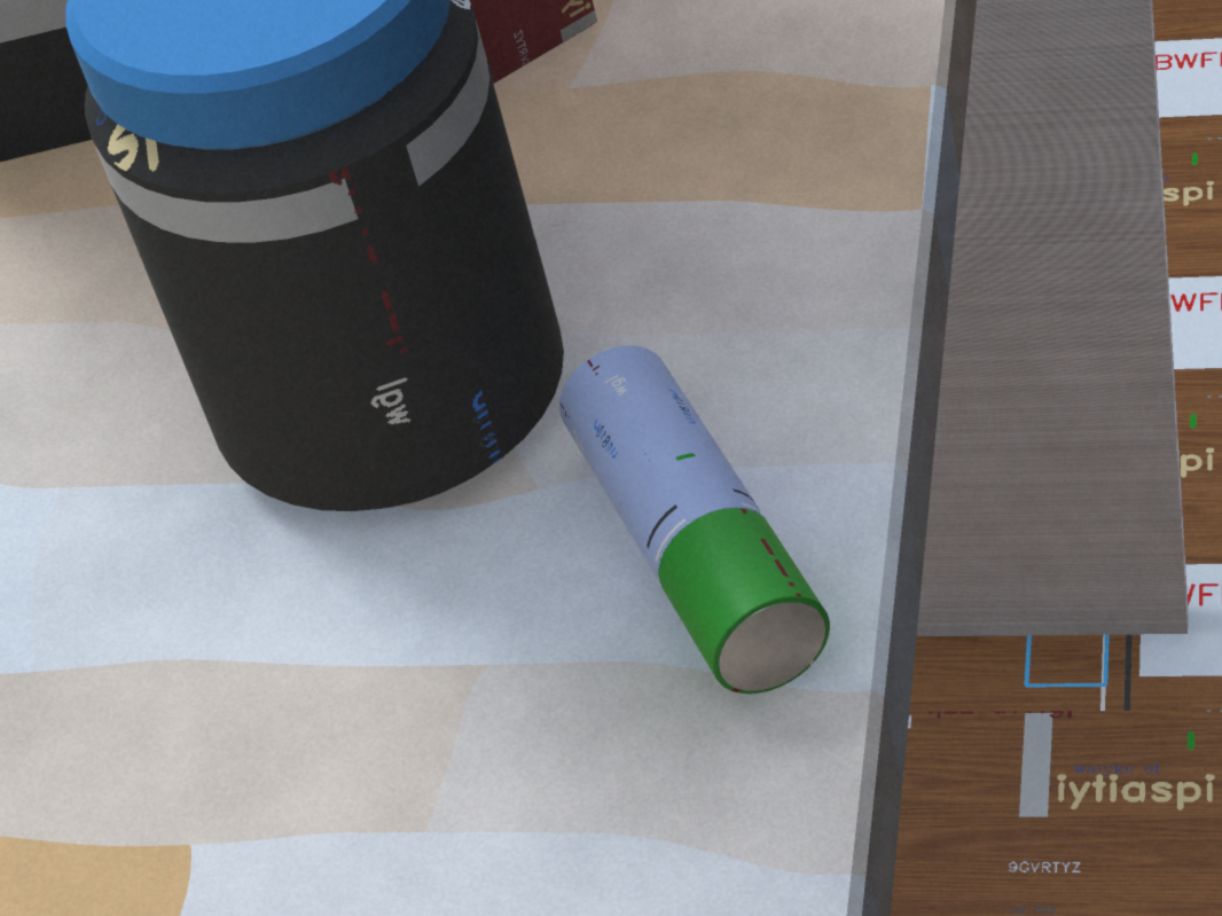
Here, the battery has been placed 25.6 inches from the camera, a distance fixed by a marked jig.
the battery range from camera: 25.6 inches
